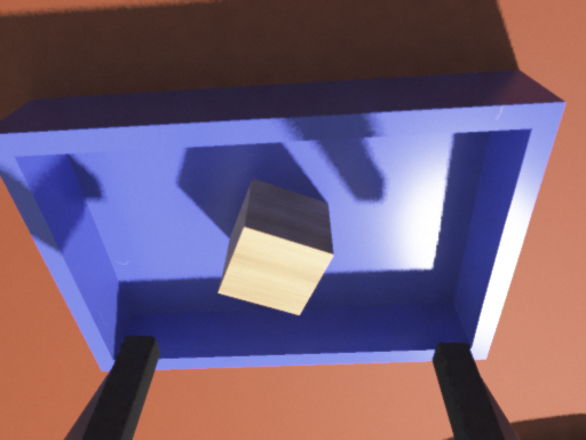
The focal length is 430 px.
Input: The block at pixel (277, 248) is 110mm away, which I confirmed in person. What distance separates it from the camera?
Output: The block at pixel (277, 248) is at a depth of 110mm.
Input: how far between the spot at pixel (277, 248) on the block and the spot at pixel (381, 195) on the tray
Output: A straight line from the spot at pixel (277, 248) on the block to the spot at pixel (381, 195) on the tray would be 39mm long.
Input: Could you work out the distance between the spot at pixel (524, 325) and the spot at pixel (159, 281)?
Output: Straight-line distance, the spot at pixel (524, 325) to the spot at pixel (159, 281): 139mm.
